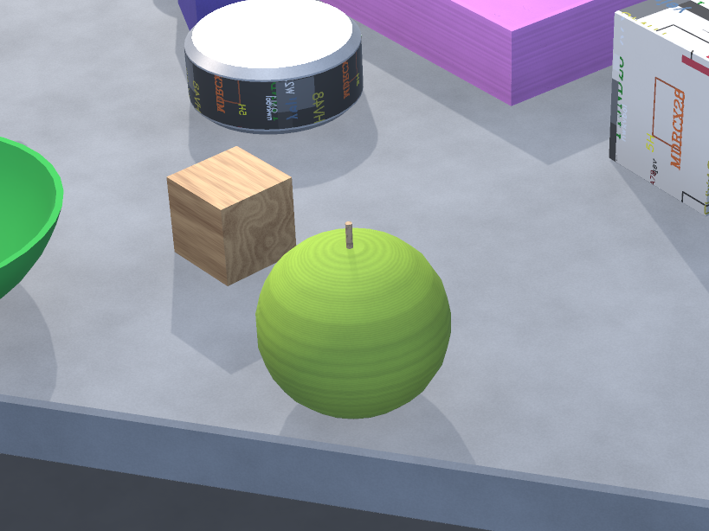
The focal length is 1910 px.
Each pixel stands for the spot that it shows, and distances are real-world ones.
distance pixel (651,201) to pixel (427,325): 8 inches
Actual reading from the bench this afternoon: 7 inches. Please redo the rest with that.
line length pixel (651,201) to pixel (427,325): 7 inches
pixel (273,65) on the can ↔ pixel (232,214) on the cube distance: 5 inches
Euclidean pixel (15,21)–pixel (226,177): 10 inches
